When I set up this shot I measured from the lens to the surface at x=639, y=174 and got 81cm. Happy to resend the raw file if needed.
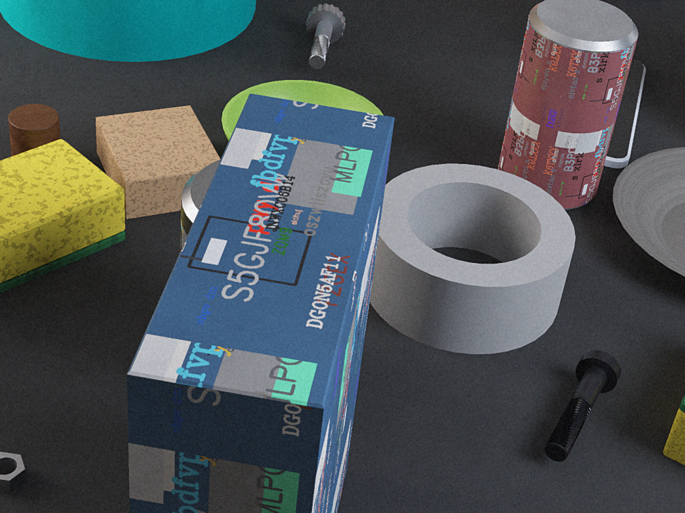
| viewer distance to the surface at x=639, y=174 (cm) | 81 |
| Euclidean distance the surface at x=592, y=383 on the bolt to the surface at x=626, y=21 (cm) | 23.5 |
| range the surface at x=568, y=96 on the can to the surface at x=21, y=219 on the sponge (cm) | 32.6 |
